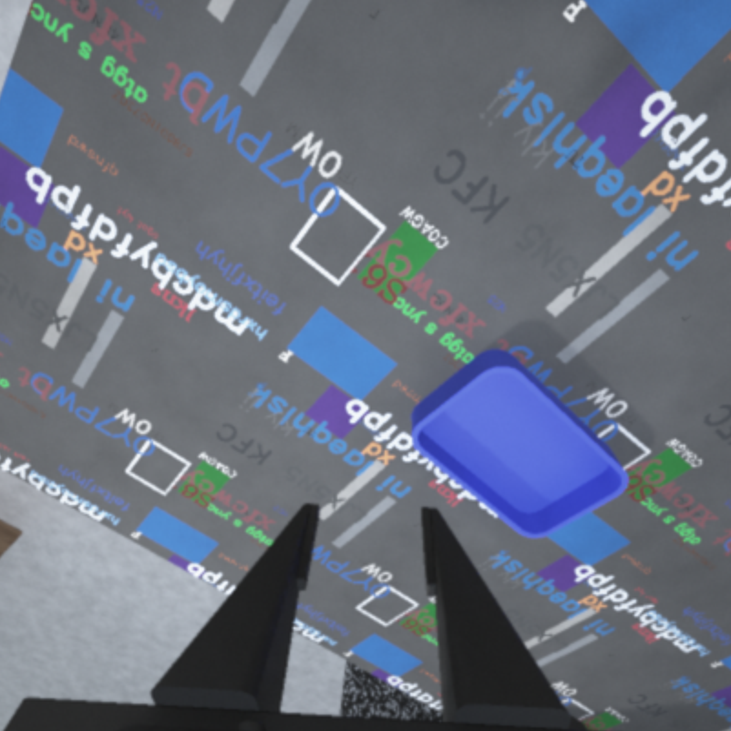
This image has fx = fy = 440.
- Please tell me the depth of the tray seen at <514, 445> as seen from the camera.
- 24.3cm.
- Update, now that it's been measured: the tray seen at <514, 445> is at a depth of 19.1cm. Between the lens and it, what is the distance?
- 19.1cm.
